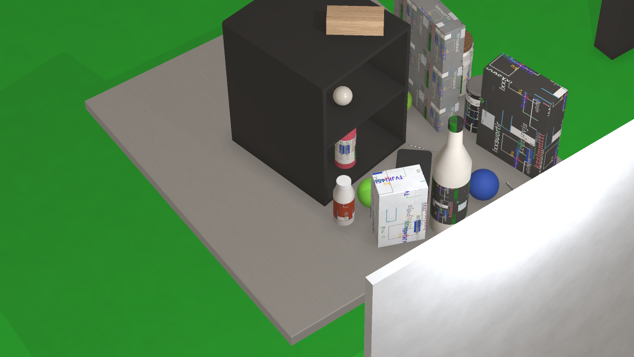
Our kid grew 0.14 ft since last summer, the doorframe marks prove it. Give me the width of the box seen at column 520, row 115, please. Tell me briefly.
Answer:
roughly 0.6 ft
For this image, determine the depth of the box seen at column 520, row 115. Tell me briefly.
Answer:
It's 9.4 ft away.
